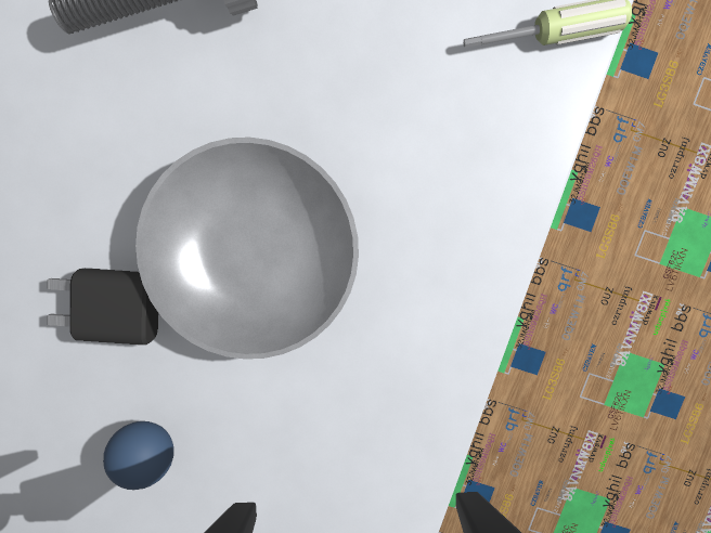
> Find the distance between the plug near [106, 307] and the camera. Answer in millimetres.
approx. 305 mm
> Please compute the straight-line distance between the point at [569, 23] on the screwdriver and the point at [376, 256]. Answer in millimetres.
approx. 172 mm
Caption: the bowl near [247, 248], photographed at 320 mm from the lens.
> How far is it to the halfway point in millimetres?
160 mm
